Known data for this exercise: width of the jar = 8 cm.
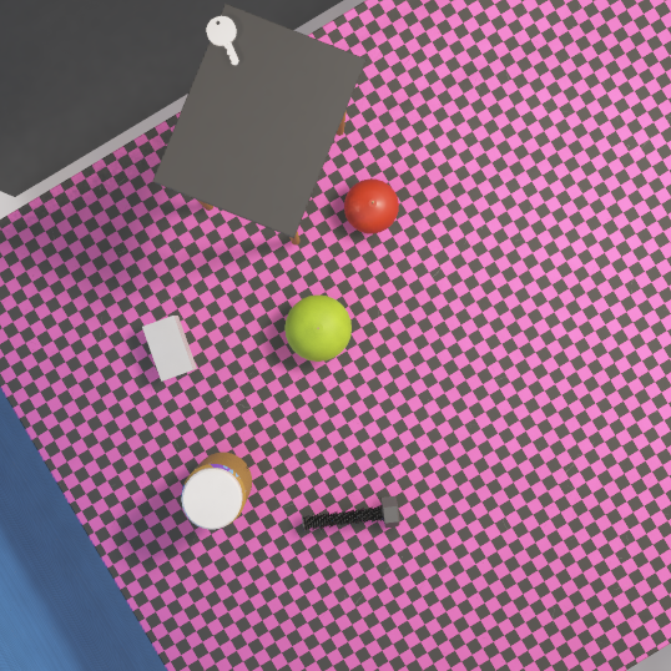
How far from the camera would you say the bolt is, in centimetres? 132.1 cm.
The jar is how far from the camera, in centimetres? 120.6 cm.
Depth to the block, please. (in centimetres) 131.6 cm.
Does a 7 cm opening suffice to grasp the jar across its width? No
